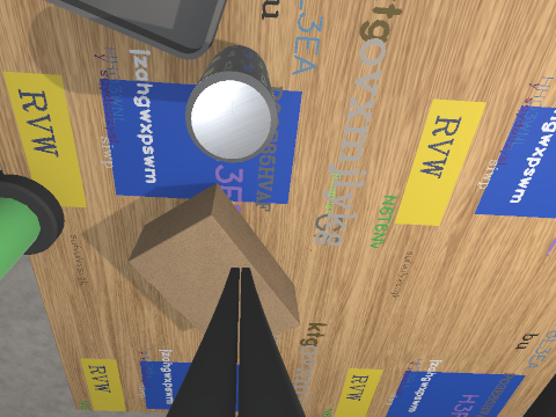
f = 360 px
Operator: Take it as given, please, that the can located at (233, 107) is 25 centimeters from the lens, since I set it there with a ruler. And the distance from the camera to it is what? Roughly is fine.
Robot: 25 centimeters.
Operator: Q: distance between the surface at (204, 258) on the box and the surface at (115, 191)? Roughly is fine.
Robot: 16 centimeters.
